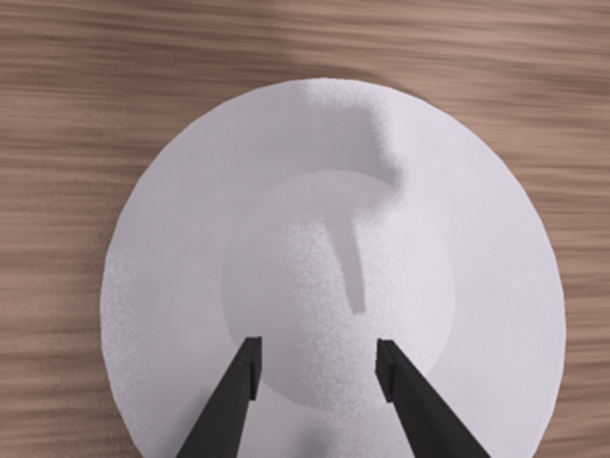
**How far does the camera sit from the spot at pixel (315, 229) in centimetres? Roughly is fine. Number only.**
17

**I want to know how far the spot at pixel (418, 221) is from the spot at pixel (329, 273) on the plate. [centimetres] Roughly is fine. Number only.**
6

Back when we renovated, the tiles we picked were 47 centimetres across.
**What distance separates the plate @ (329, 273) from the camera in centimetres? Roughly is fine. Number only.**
17

